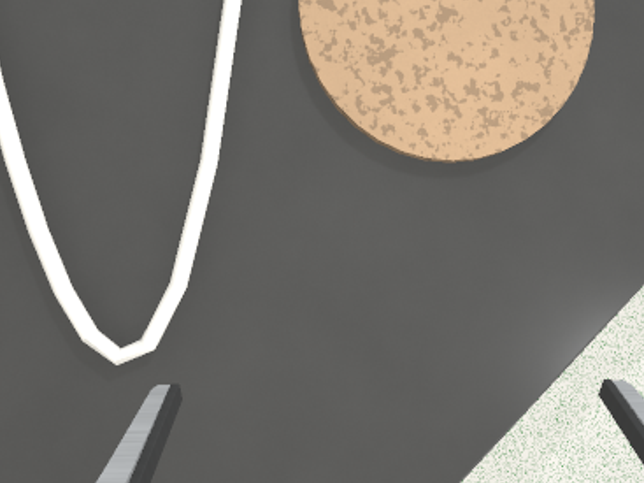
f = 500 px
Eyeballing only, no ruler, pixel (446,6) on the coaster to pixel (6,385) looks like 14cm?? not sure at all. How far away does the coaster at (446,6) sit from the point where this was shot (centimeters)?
15.7
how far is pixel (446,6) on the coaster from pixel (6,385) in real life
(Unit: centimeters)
17.7
